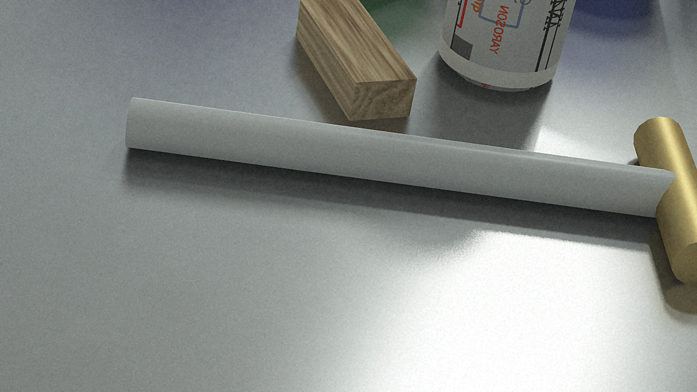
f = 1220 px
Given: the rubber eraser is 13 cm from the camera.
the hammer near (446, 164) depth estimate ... 60.2 cm.
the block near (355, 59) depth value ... 66.6 cm.
